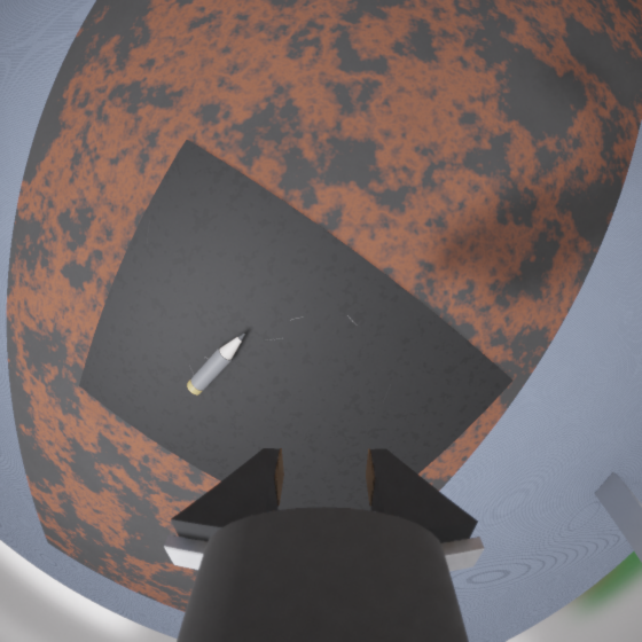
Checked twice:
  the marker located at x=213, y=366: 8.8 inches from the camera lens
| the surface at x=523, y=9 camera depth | 5.5 inches |
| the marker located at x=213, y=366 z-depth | 8.8 inches |
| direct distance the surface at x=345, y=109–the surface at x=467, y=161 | 3.4 inches |
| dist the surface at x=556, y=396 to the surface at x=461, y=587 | 48.8 inches |
